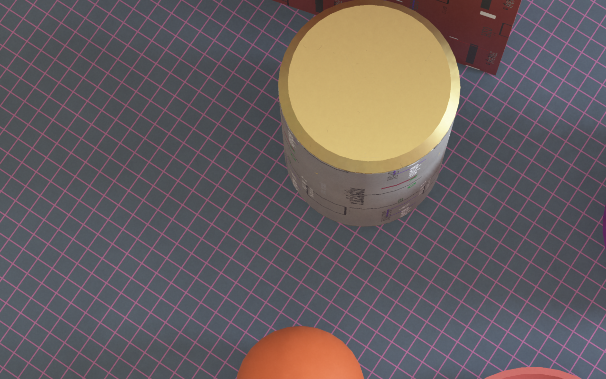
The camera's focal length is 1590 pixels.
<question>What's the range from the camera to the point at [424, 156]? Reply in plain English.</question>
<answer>The point at [424, 156] sits 0.643 metres from the camera.</answer>
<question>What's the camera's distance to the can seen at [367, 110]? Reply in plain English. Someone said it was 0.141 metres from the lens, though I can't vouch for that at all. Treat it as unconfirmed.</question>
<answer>The depth of the can seen at [367, 110] is 0.642 metres.</answer>
